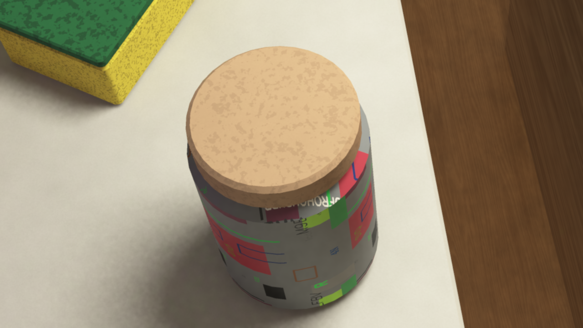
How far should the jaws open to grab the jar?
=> Probably around 7.1 cm.
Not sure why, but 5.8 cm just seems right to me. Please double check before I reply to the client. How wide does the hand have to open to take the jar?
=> Approximately 7.1 cm.
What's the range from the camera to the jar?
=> Its depth is about 40.9 cm.
